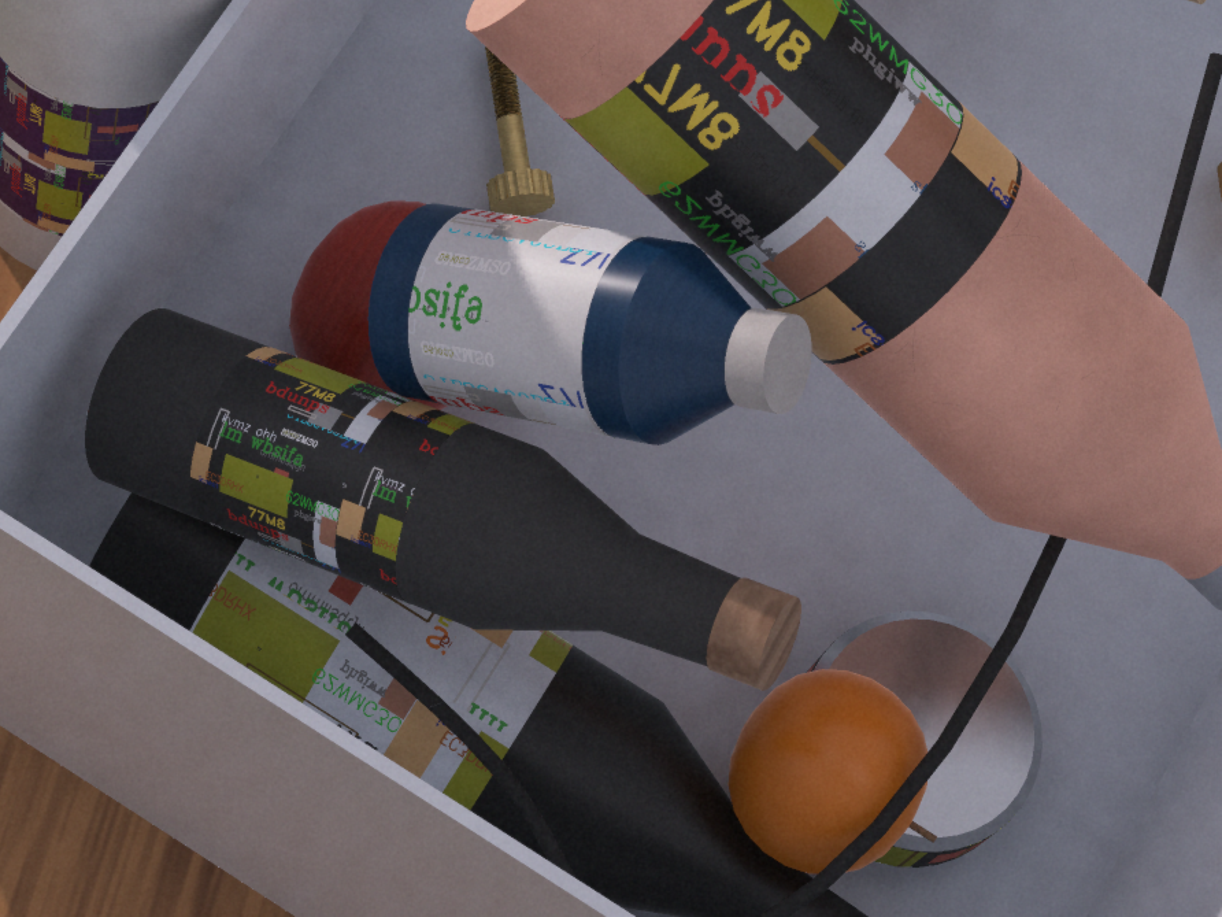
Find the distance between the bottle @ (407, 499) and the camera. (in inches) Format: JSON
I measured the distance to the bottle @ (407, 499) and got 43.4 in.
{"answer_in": 43.4}

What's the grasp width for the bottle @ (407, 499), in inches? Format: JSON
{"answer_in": 2.3}

